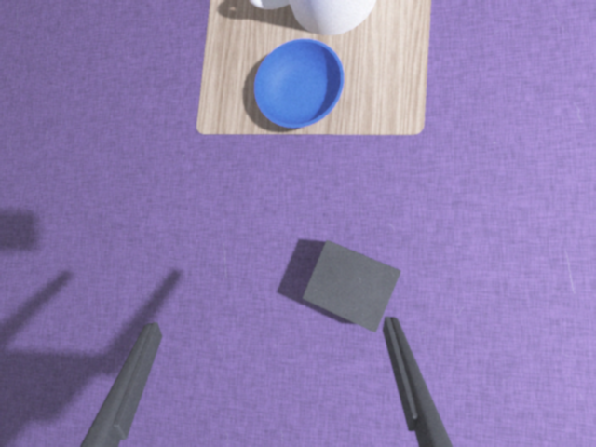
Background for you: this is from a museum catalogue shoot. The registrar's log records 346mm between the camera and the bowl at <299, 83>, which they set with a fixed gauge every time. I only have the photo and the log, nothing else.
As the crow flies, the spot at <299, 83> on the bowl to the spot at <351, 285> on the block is 192mm.
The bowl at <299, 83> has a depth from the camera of 346mm.
